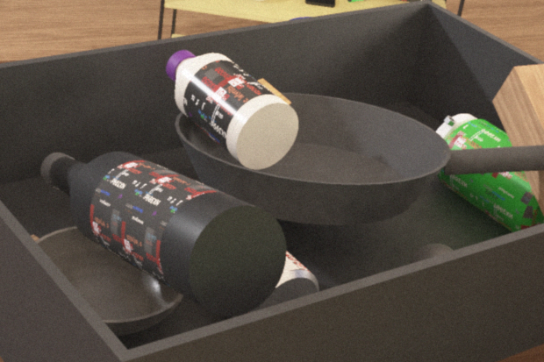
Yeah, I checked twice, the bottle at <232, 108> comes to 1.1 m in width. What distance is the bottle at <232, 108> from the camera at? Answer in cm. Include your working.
1.1 m can't be right, so I'll go by the picture.
Actual size ≈ 6.1 cm
Endpoints: (206, 133), (251, 76)
Size in pixels = √((251 - 206)² + (133 - 76)²) = 73 px
Focal length ≈ 1150 px
Depth = focal length · actual size / size in pixels = 1150 · 6.1 / 73 = 96.1 cm
